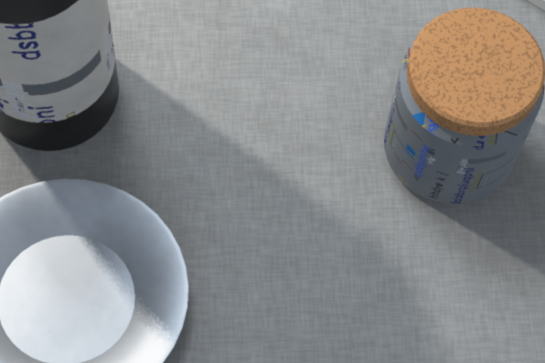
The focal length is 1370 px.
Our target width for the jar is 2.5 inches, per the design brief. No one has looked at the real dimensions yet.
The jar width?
3.2 inches
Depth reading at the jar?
30.3 inches
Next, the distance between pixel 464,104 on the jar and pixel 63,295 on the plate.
10.5 inches
